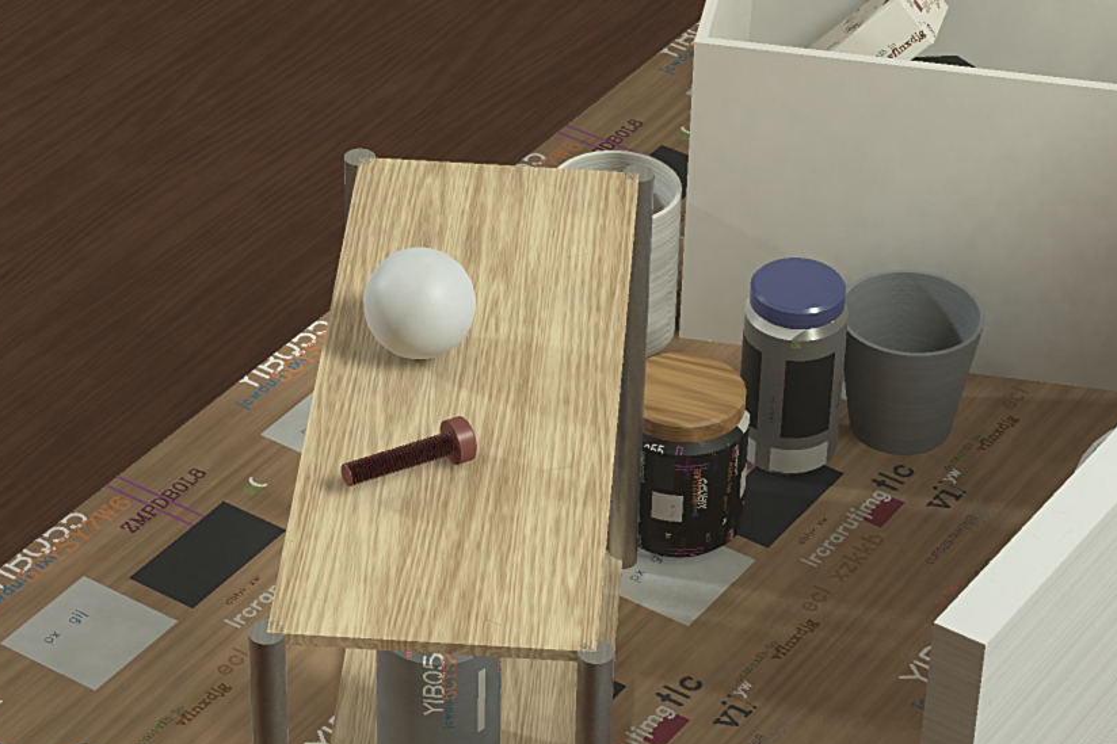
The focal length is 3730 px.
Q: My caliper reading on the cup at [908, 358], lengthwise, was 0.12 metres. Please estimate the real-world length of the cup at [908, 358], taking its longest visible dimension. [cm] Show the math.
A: Real size ≈ 12.0 cm, as given
There's nothing to calculate: the length is 12.0 cm.
